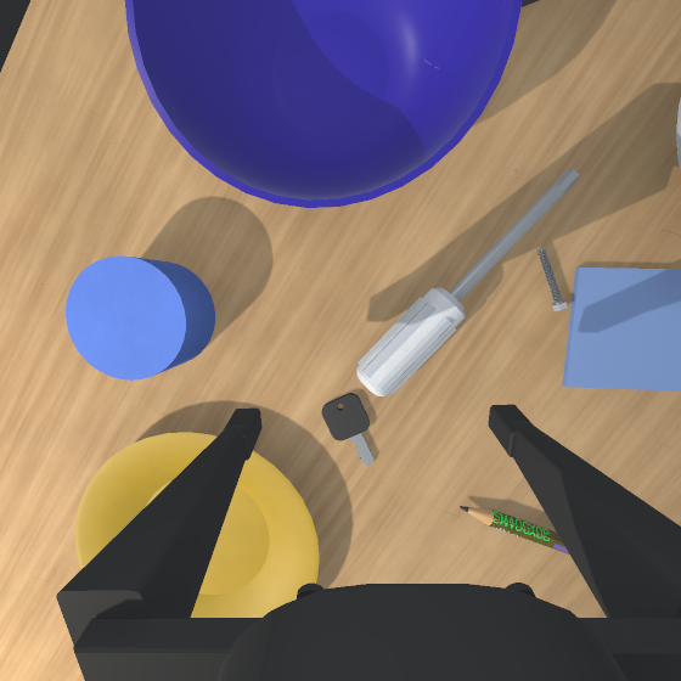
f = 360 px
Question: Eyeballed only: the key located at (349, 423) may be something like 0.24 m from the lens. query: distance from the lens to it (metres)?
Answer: ~0.2 m

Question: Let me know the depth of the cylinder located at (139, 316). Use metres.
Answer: ~0.17 m

